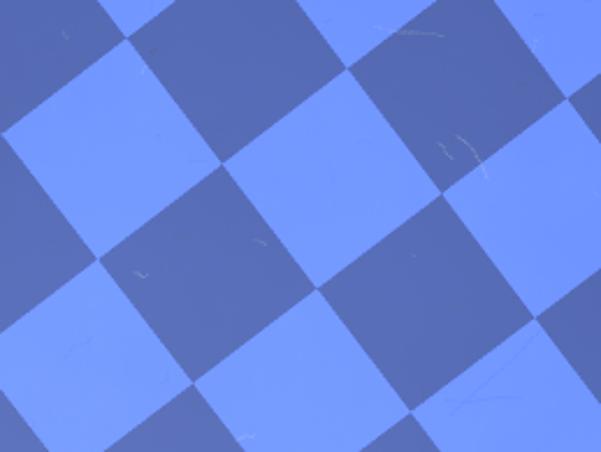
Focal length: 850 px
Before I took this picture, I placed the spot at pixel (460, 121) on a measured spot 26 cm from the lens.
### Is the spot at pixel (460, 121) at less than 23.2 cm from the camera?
no

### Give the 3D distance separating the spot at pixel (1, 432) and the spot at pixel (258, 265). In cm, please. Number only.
9

